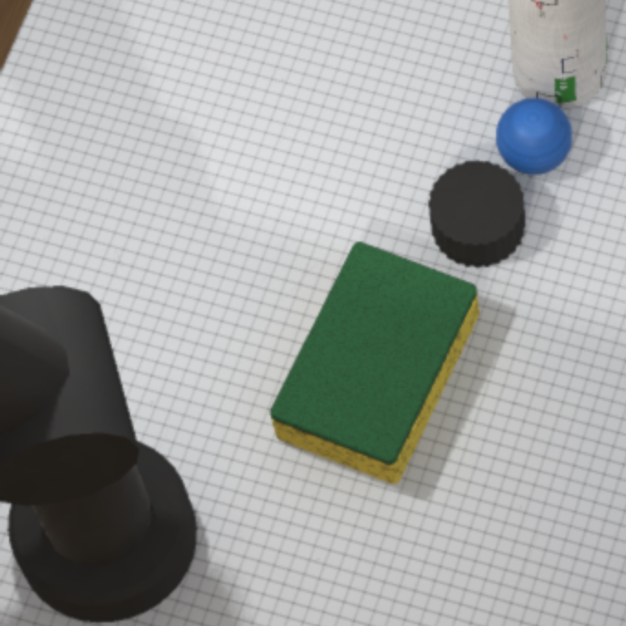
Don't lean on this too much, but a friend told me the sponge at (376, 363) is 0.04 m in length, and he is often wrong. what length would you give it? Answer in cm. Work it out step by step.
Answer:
Depth ≈ 156.5 cm
Opposite edges: (328, 459), (422, 264)
Size in the image = √((422 − 328)² + (459 − 264)²) = 216 px
Focal length ≈ 2930 px
Actual size = depth × size in the image / focal length = 156.5 × 216 / 2930 = 11.5 cm
